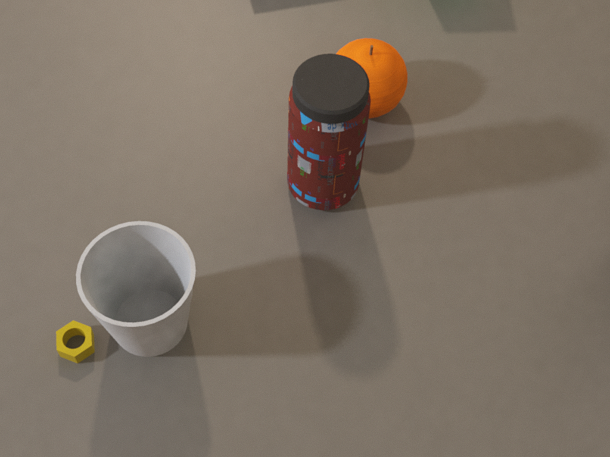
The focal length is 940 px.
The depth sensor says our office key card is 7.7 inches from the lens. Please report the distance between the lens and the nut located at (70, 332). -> ~27.7 inches
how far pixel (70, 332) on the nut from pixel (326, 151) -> ~9.3 inches
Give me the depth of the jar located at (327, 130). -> ~26.4 inches
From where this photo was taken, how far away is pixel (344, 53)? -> ~30.7 inches
